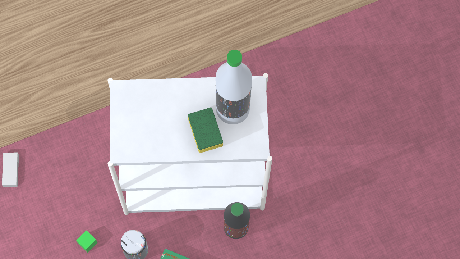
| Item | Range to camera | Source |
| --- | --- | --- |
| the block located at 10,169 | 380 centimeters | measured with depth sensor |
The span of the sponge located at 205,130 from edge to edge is 8 centimeters.
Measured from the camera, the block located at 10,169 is 380 centimeters away.
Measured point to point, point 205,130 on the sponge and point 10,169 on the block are 91 centimeters apart.
